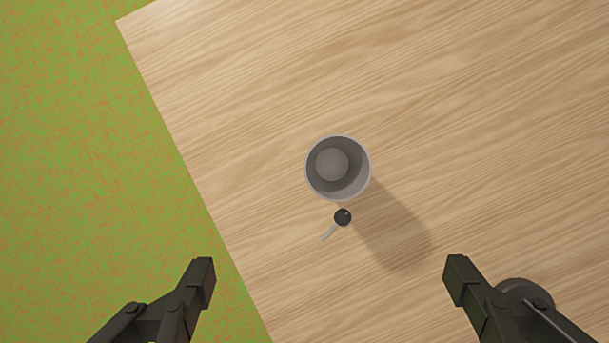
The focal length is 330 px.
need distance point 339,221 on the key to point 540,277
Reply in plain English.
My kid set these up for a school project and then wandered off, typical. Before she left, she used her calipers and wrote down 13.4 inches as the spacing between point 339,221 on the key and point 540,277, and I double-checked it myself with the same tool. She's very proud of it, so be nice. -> 13.4 inches
